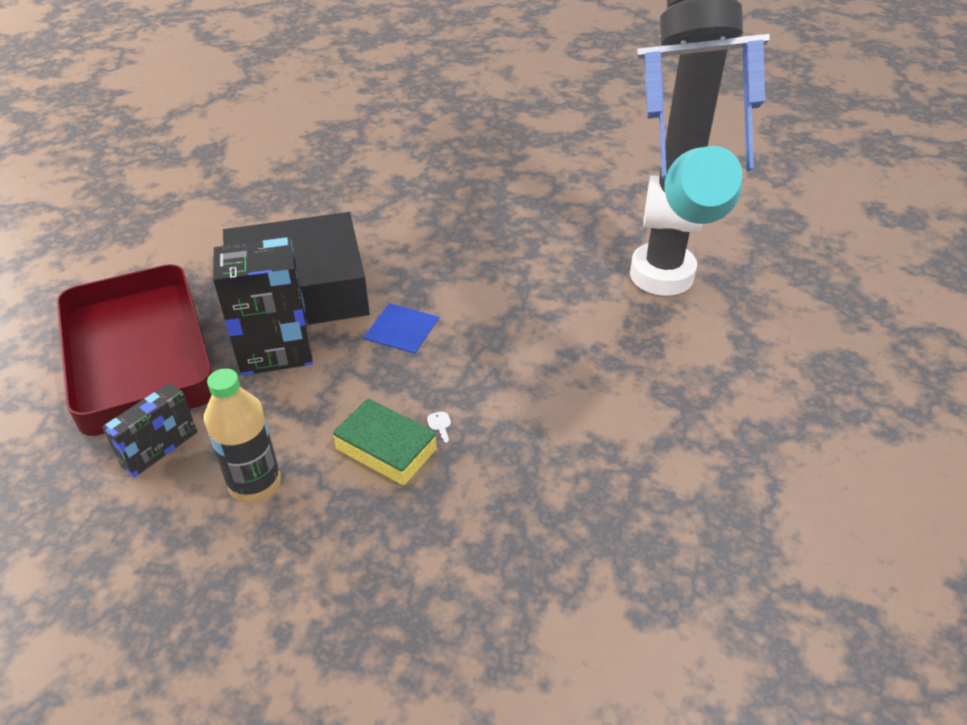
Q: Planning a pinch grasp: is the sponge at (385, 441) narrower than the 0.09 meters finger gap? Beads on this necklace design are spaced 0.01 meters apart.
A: yes
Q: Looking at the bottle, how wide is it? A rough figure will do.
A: 0.06 meters
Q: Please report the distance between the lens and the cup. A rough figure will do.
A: 0.73 meters
